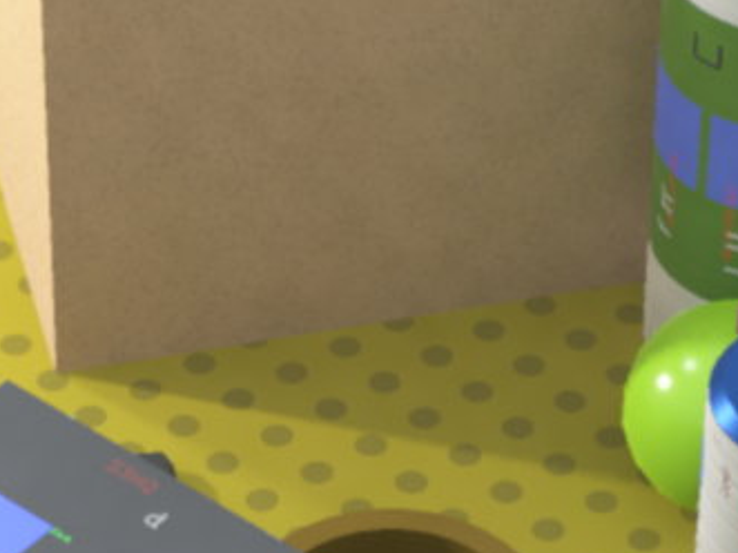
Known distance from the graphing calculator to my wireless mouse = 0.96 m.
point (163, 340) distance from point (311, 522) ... 0.09 m
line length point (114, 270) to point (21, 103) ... 0.06 m
